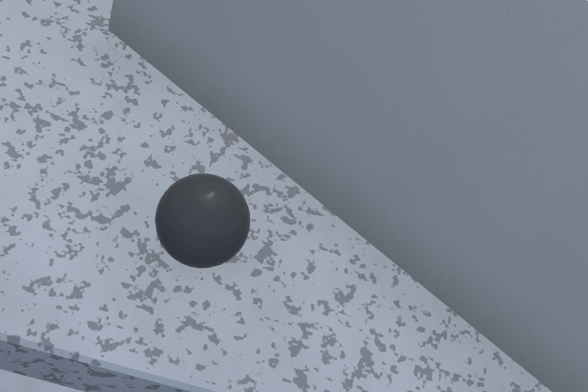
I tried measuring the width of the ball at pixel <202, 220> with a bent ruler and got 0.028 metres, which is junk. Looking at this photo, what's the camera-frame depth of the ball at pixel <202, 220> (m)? 0.385
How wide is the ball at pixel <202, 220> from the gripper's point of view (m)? 0.039
